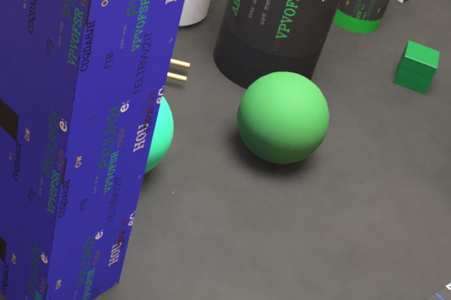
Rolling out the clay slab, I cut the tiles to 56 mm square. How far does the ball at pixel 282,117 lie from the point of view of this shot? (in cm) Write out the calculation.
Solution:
Real span ≈ 6.4 cm
Edge pixels: (237, 117), (328, 117)
Span in the image = 328 - 237 = 91 px
Focal length ≈ 760 px
Distance from the camera = focal length * real span / span in the image = 760 * 6.4 / 91 = 53.5 cm
